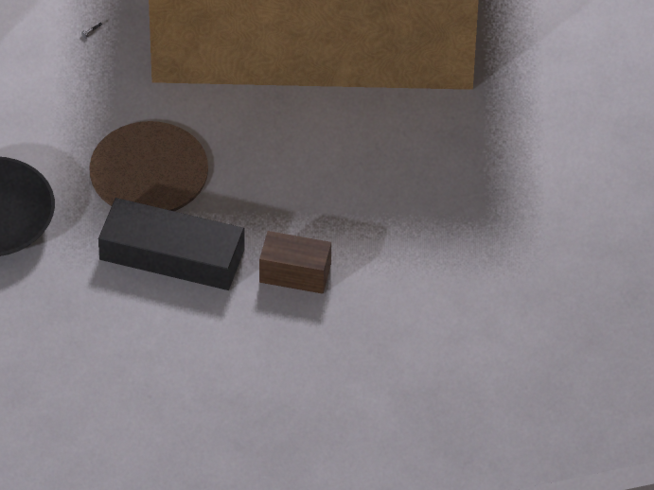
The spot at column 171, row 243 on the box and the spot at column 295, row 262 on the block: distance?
0.11m.
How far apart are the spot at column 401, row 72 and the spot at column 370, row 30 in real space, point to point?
0.06m.
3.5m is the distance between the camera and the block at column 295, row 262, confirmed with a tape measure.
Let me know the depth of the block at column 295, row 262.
3.5m.
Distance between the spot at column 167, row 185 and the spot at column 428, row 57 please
0.27m.
